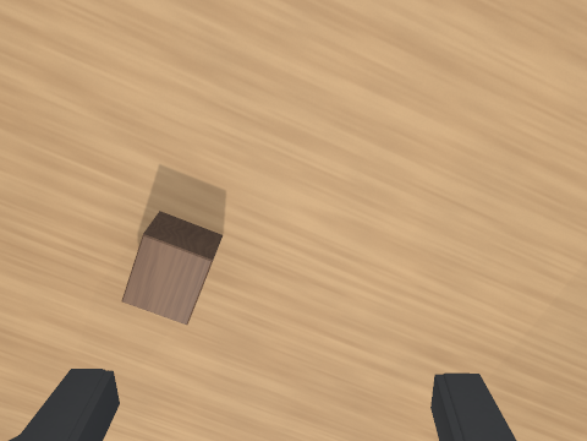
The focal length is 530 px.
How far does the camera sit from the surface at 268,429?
Approx. 33.3 cm.
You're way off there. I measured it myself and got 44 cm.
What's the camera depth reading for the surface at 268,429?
44 cm.
